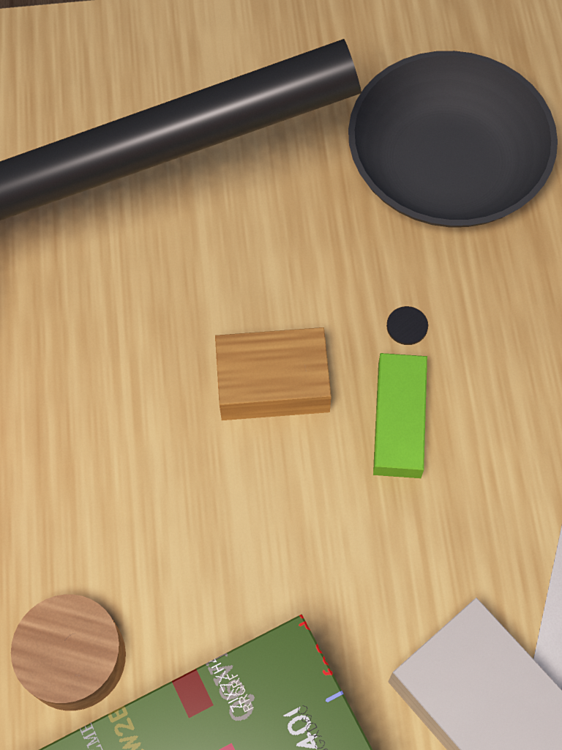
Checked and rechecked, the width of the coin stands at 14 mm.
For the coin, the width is 14 mm.
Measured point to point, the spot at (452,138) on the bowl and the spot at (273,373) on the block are 119 mm apart.
